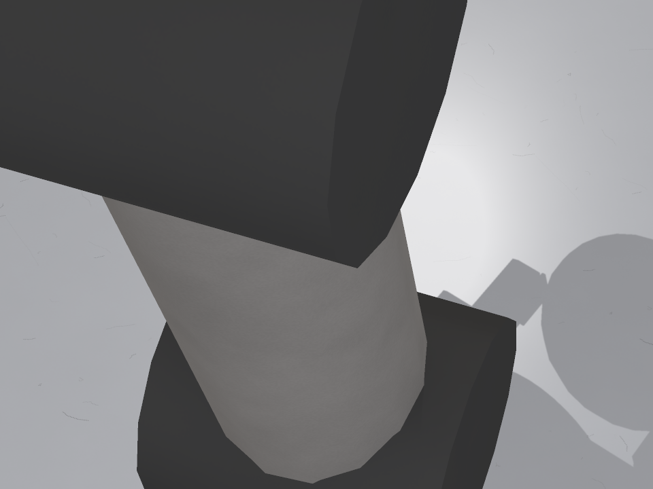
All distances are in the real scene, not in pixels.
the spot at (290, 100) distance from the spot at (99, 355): 51.9 cm.
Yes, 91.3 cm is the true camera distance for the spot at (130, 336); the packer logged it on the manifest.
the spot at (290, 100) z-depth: 37.7 cm.
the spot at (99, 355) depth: 90.5 cm.
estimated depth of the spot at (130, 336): 91.3 cm.
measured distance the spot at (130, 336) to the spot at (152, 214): 46.4 cm.
